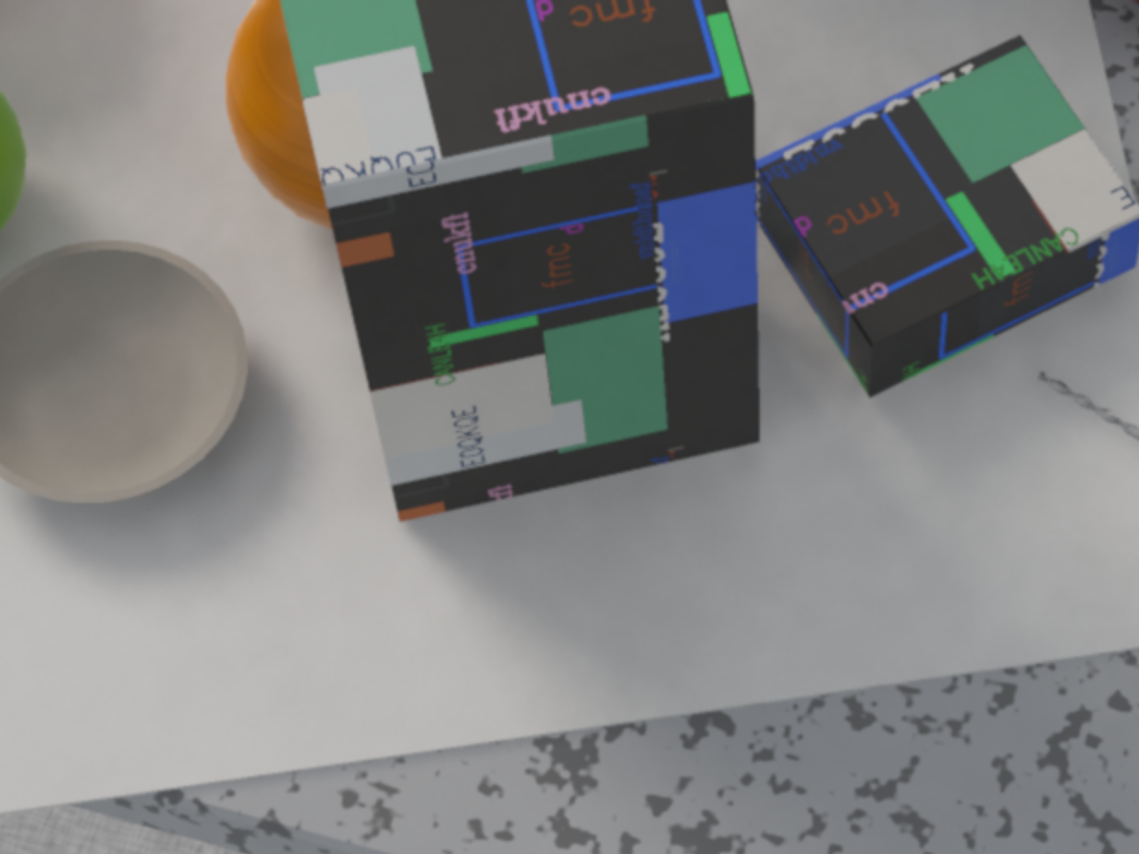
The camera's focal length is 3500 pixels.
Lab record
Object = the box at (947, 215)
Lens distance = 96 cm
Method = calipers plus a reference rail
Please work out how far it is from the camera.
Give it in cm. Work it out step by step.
Distance from the camera ≈ 96.0 cm (as stated)
No estimate is needed, so the answer is 96.0 cm.
